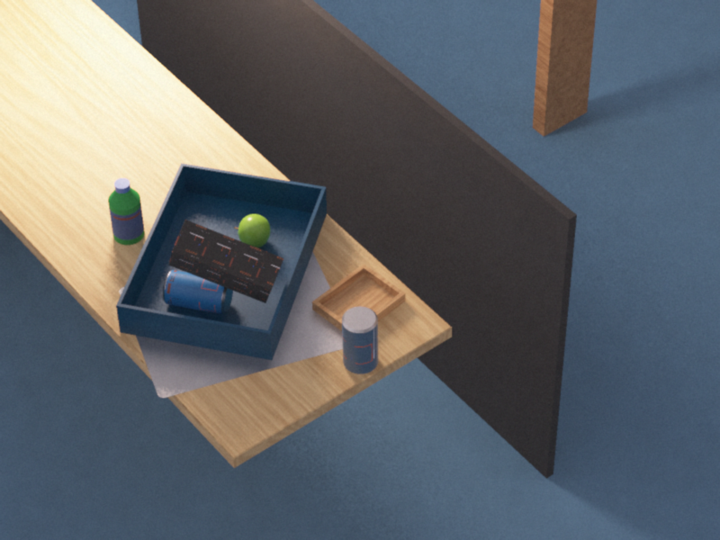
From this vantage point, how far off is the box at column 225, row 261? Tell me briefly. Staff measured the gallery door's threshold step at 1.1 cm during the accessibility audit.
372 cm.

